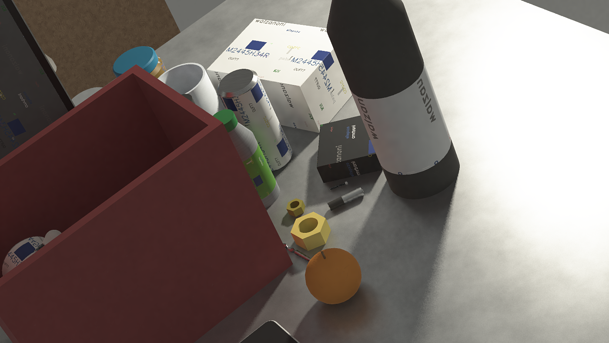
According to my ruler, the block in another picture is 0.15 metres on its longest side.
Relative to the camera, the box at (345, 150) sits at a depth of 1.53 metres.
